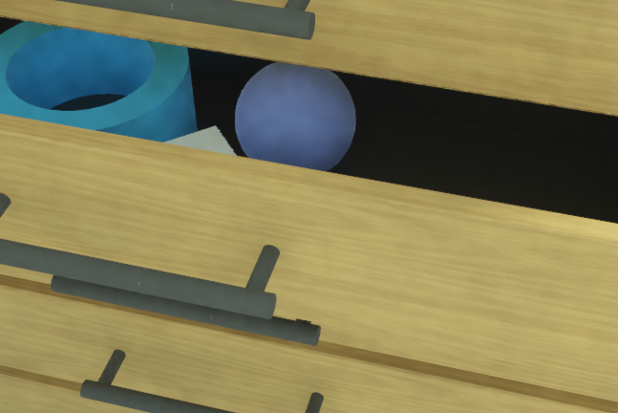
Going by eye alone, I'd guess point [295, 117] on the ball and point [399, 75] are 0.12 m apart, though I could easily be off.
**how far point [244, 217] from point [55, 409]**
Approximately 0.346 m

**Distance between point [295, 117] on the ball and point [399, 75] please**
Approximately 0.071 m

